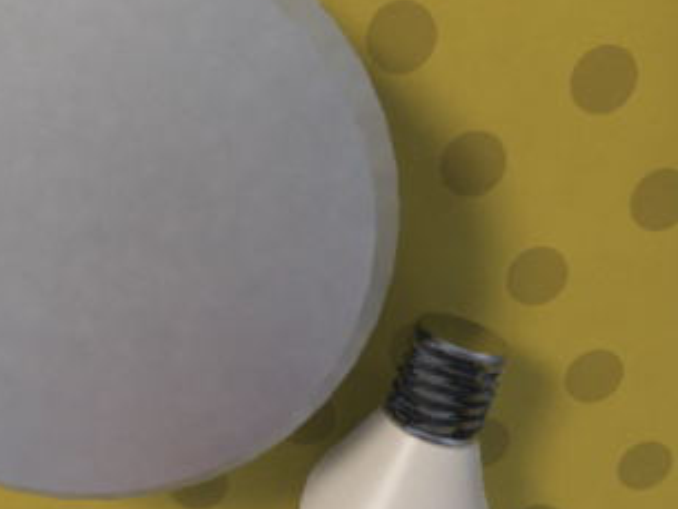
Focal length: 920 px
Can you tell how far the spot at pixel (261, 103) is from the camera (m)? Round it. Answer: about 0.12 m
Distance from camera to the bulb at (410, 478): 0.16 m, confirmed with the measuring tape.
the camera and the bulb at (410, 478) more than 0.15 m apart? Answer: yes
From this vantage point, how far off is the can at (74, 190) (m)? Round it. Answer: about 0.13 m
